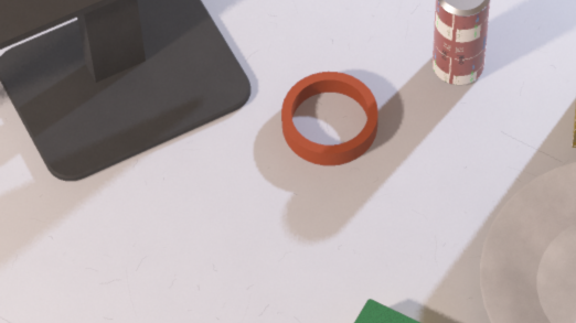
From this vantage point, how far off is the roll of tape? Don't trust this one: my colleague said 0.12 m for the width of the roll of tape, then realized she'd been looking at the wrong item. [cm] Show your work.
Physical size ≈ 9.4 cm
Opposite edges: (281, 119), (376, 119)
Apparent size = 376 - 281 = 95 px
Focal length ≈ 2330 px
Depth = focal length · physical size / apparent size = 2330 · 9.4 / 95 = 230.5 cm
